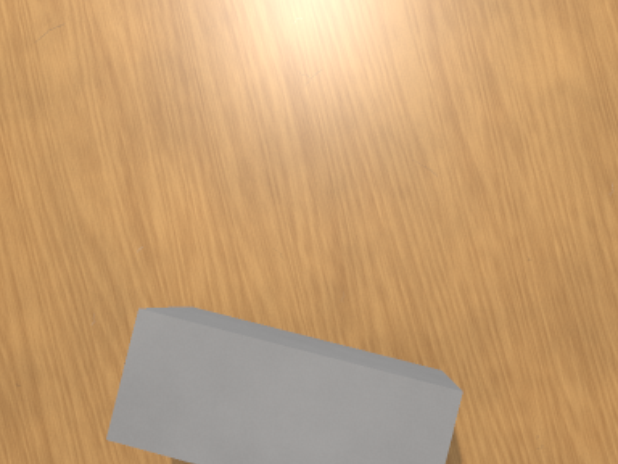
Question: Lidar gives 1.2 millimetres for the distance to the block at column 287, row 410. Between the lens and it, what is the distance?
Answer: That 1.2 millimetres doesn't fit this picture. I'd estimate 221 millimetres.

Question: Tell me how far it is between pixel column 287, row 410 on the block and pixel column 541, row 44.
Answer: 194 millimetres.

